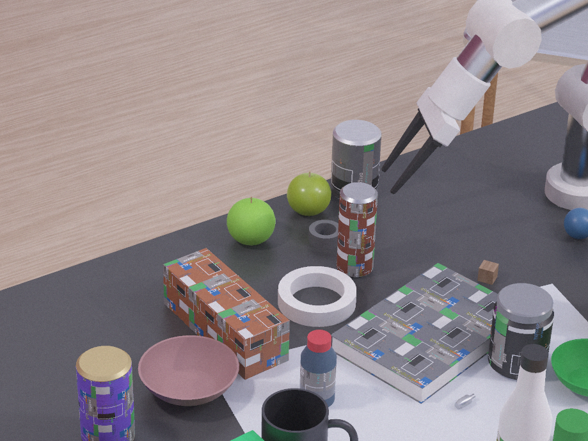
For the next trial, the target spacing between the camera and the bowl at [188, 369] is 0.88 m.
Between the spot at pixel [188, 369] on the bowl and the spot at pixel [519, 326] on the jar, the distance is 0.43 m.
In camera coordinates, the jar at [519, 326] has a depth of 1.96 m.
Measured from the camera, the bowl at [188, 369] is 2.01 m away.
